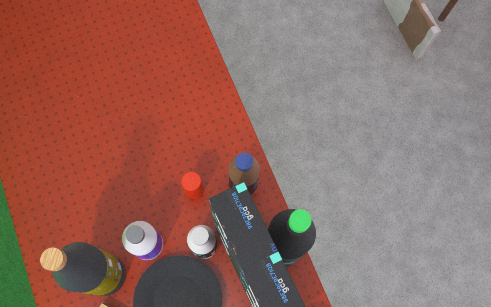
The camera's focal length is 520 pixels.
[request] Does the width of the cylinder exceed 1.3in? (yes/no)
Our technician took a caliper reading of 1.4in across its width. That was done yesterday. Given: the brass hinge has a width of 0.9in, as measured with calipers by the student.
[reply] Yes.
